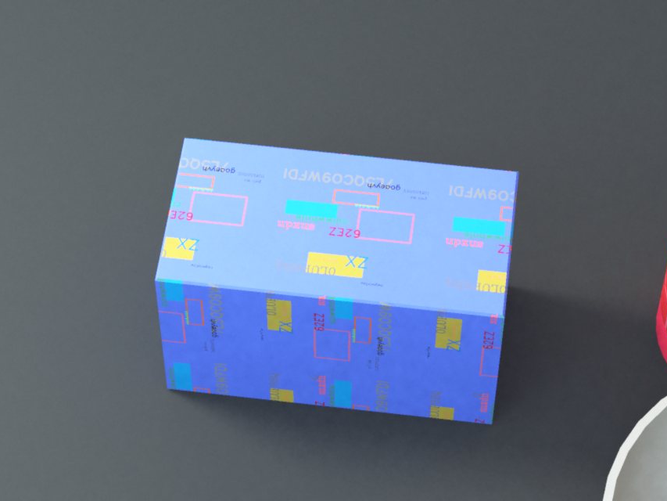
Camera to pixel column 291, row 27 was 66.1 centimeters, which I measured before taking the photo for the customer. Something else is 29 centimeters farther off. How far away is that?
95.1 centimeters

